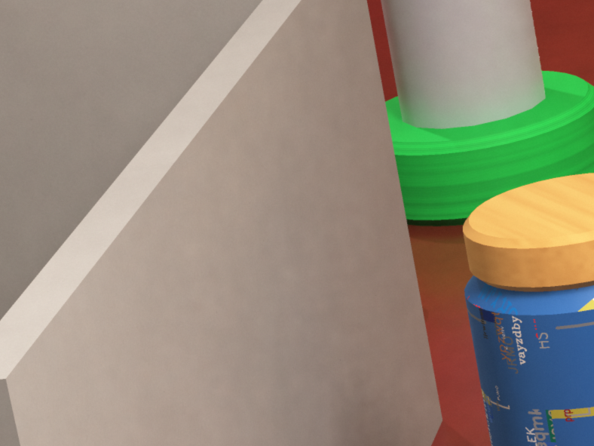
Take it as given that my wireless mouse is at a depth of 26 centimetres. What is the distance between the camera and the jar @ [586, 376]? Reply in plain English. I'd say 94.2 centimetres.
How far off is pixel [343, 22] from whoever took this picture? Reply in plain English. Pixel [343, 22] sits about 110.9 centimetres away.
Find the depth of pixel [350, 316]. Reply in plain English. About 107.6 centimetres from the camera.
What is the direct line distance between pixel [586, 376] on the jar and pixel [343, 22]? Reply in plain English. Close to 20.6 centimetres.
